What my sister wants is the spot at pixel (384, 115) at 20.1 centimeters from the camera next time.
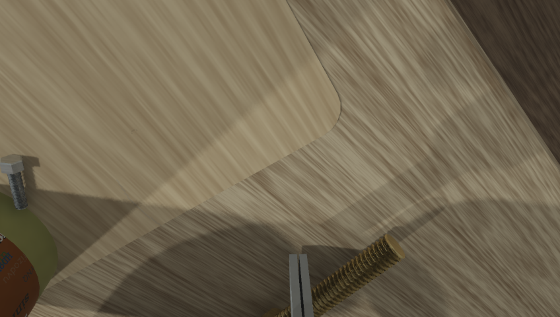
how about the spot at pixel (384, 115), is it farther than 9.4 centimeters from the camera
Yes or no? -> yes
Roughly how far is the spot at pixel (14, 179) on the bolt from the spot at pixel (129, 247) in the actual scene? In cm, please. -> 4.9 centimeters
